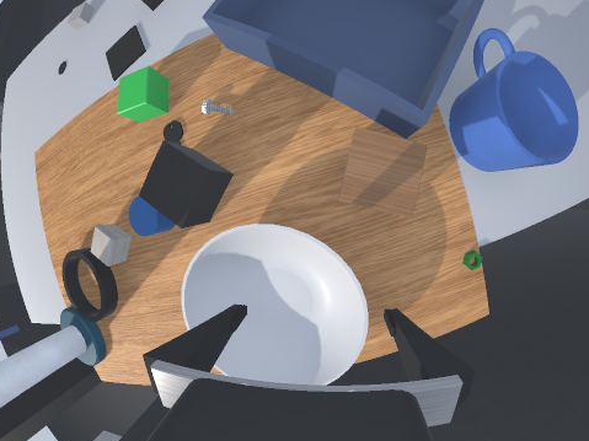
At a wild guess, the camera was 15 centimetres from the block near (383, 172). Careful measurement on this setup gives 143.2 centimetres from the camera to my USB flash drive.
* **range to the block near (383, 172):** 17.7 centimetres
